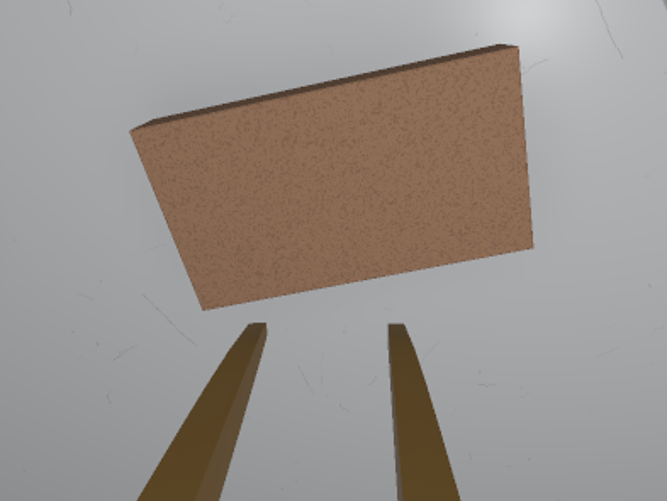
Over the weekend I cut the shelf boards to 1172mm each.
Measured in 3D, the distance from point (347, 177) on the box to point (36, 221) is 180mm.
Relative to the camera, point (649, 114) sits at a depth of 215mm.
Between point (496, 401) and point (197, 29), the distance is 290mm.
